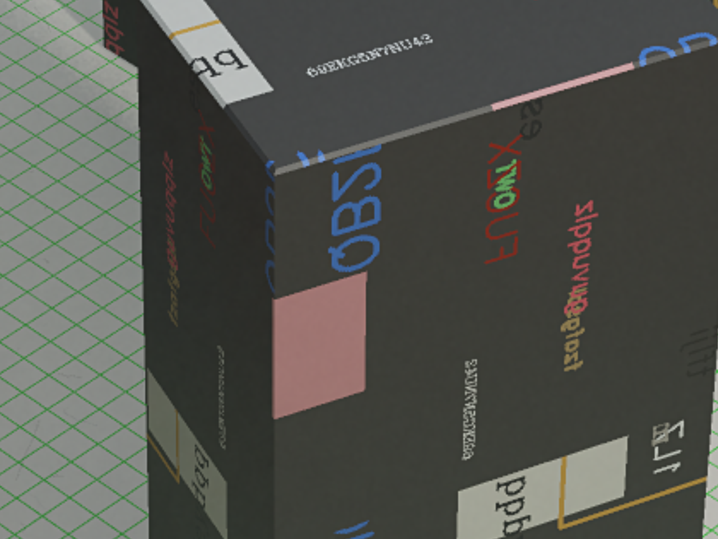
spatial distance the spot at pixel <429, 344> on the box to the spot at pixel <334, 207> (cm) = 4.5
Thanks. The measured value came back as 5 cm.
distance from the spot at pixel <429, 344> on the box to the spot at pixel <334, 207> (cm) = 5
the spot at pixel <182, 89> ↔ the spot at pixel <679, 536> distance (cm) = 16.9
